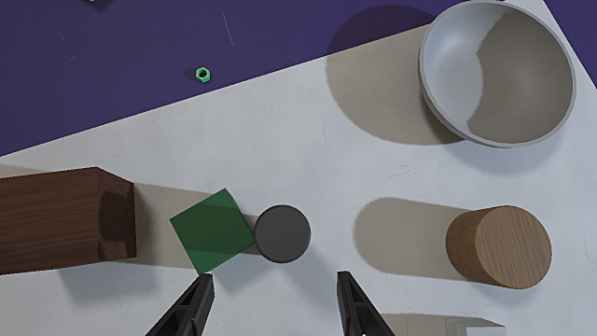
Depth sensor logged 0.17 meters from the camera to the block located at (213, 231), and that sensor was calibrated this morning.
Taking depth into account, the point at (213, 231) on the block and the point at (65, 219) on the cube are 0.067 meters apart.
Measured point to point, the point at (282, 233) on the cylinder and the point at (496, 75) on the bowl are 0.203 meters apart.
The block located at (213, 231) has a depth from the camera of 0.17 meters.
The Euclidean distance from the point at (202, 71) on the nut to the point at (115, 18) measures 0.073 meters.
